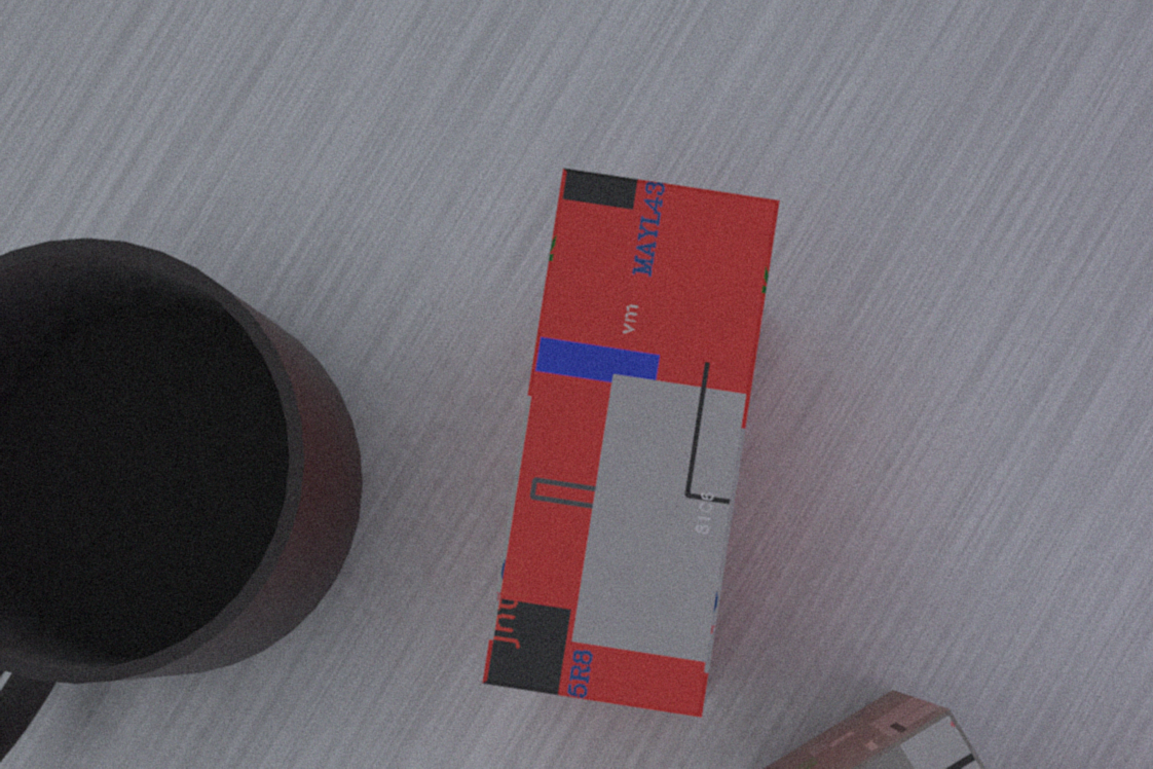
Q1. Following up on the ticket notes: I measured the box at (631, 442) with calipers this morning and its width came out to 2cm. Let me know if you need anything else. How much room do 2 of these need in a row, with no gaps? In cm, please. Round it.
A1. 4cm

